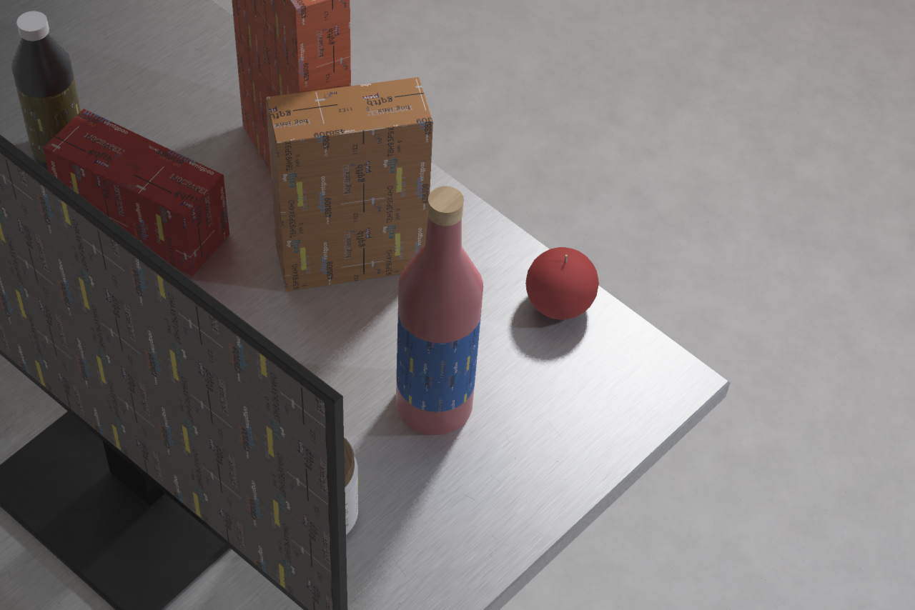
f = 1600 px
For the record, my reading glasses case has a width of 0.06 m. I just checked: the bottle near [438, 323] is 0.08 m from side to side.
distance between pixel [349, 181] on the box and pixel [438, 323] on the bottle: 0.23 m
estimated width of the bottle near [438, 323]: 0.08 m
